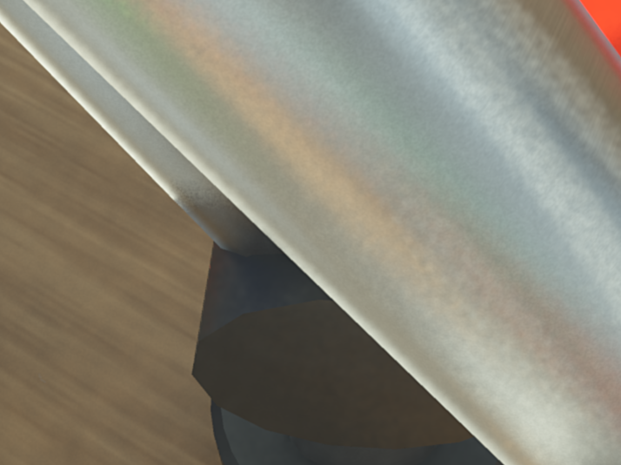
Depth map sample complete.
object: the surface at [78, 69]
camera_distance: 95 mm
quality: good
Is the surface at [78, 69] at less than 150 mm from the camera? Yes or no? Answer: yes
